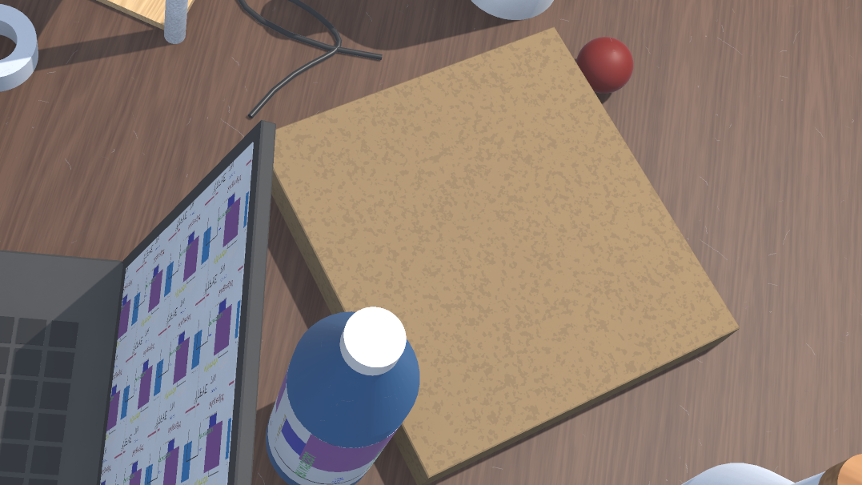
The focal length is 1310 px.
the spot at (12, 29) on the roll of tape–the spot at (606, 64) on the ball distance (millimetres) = 402
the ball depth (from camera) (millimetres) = 900
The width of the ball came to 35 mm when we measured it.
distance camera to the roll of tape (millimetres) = 864
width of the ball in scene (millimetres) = 35
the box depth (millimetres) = 833
